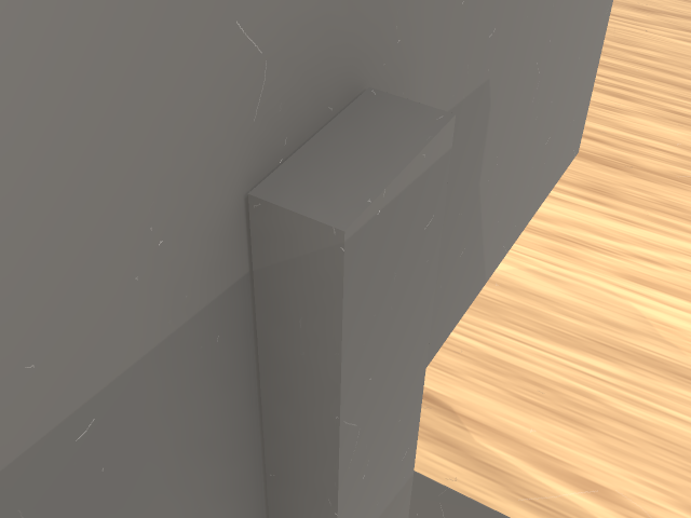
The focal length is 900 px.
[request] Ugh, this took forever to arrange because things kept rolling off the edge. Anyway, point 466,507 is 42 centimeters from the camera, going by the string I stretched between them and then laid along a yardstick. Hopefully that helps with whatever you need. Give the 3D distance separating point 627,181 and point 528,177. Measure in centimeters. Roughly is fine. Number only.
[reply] 26
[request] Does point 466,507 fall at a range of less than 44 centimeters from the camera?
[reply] Yes.
